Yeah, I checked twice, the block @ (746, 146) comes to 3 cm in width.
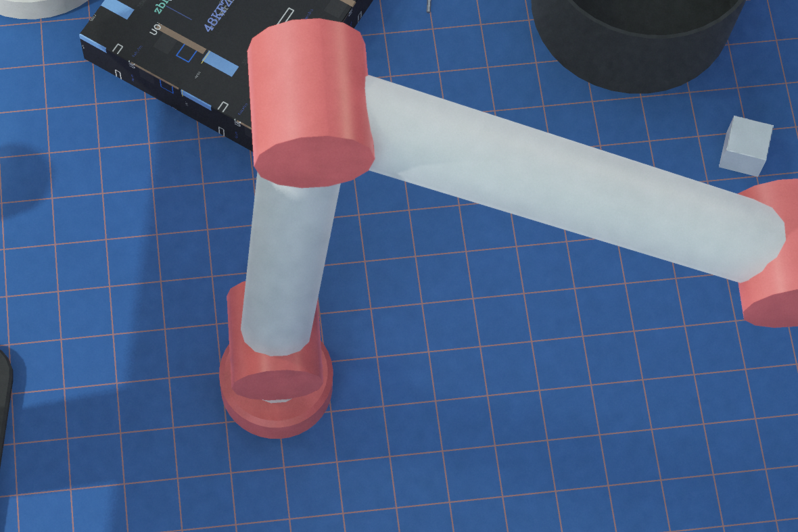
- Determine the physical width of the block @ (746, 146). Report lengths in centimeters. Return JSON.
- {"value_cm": 3}
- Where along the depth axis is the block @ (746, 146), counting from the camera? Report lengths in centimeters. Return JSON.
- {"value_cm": 135}
